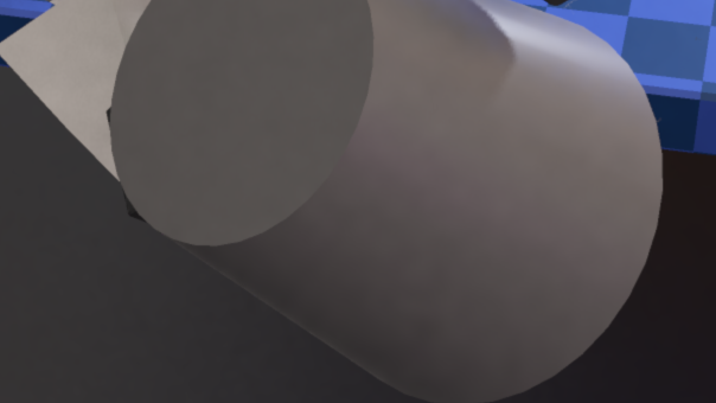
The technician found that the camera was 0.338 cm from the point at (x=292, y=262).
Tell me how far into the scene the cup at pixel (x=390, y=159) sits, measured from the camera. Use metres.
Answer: 0.33m
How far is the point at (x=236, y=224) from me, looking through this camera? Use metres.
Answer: 0.333m
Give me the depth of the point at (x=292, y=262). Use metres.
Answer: It looks closer to 0.338m, so I'd double-check that 0.338 cm.
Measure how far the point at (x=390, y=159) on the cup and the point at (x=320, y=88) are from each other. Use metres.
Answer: 0.016m
